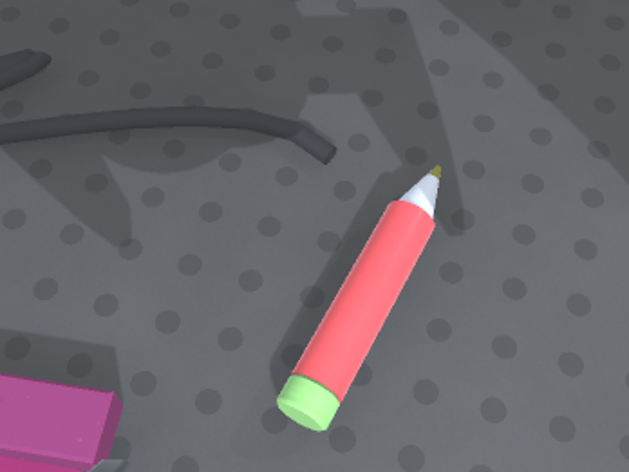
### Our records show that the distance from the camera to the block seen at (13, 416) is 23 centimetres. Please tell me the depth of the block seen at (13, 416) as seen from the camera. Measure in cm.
23

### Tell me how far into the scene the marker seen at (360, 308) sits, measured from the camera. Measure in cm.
24.7

